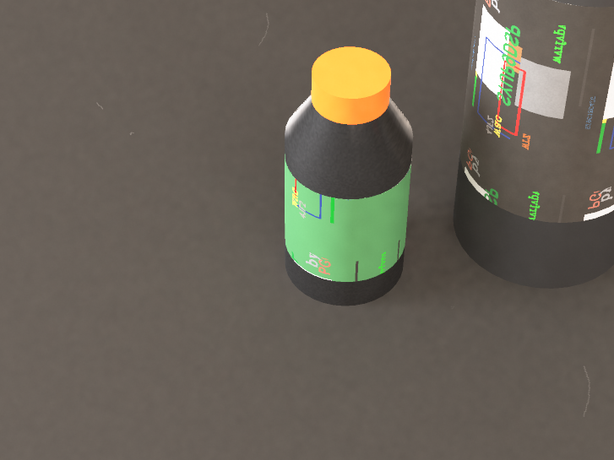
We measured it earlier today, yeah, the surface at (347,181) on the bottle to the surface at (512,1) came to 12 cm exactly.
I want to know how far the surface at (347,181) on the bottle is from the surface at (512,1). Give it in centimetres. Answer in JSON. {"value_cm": 12}
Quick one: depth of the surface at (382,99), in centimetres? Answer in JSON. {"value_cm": 76.6}
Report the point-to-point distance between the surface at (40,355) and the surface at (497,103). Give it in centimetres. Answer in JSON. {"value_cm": 26.5}
